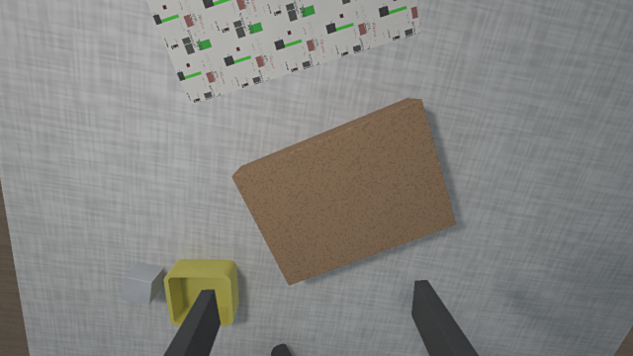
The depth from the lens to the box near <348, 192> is 34.1 cm.
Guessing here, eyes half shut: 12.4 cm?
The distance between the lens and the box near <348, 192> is 34.1 cm.
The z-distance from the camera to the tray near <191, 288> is 43 cm.
